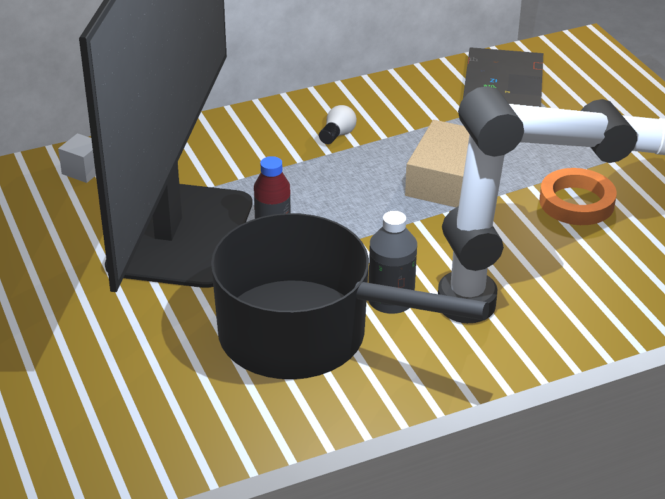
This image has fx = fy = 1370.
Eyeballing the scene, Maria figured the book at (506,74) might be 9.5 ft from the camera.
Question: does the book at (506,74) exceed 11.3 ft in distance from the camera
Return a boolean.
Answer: false

